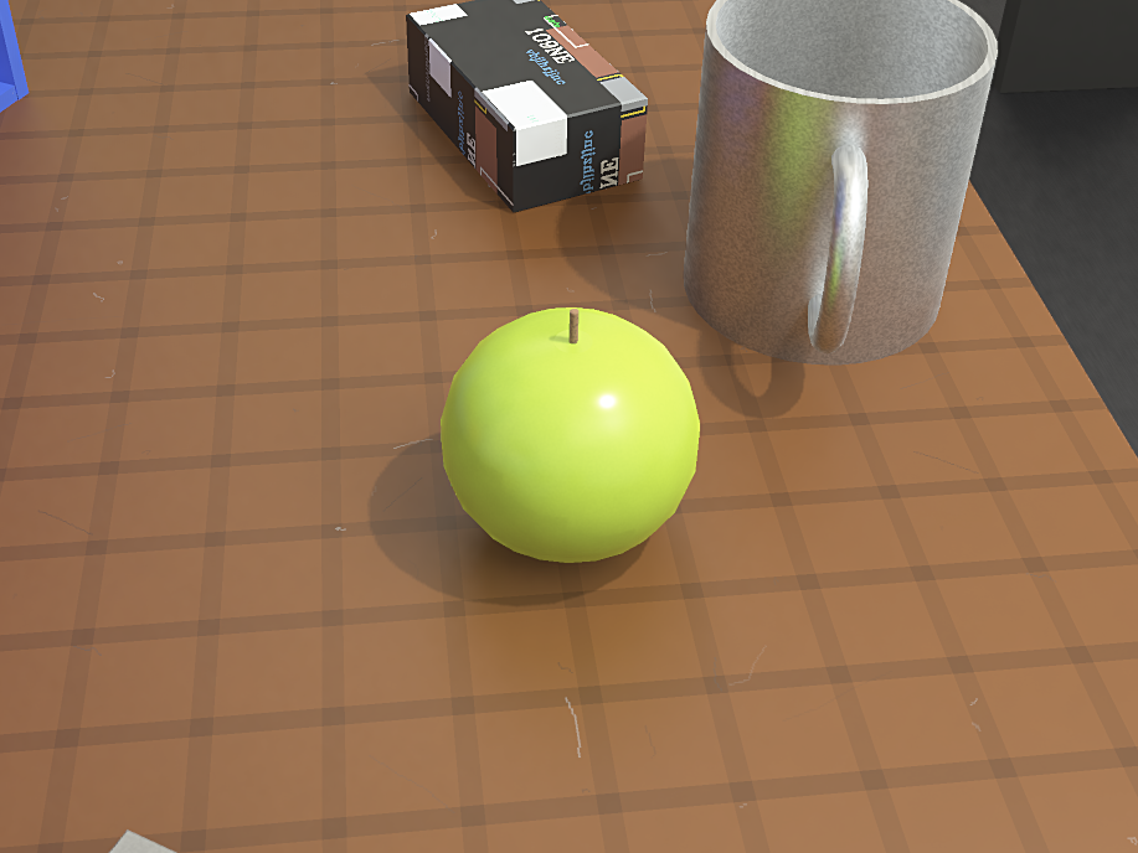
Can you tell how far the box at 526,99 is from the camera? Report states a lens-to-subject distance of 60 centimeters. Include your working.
Distance ≈ 60.0 cm (from the question)
There's nothing to calculate: the depth is 60.0 cm.
